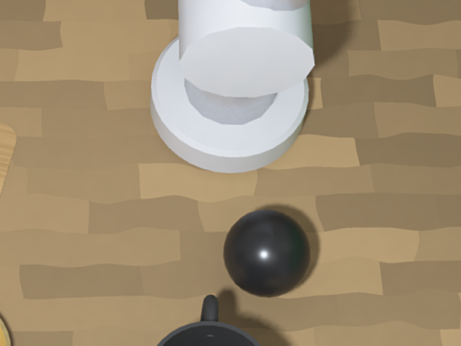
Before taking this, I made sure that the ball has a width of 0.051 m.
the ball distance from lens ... 0.838 m
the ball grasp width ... 0.051 m
